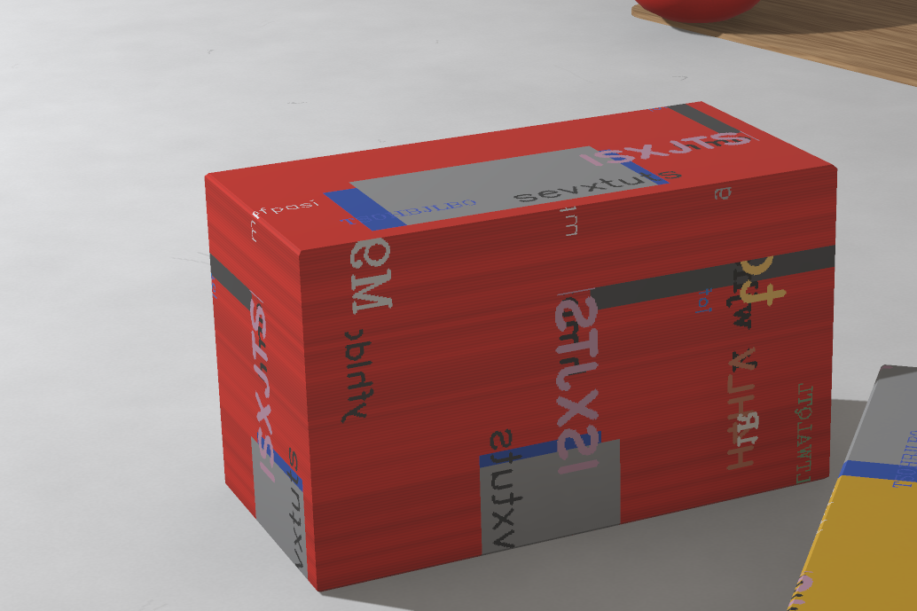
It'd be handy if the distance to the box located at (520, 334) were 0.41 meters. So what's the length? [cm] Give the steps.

Depth: about 52.7 cm
Edge pixels: (219, 389), (833, 299)
Size in pixels = sqrt((833 - 219)^2 + (389 - 299)^2) = 621 px
Focal length: about 2390 px
Real size = depth * size in pixels / focal length = 52.7 * 621 / 2390 = 13.7 cm
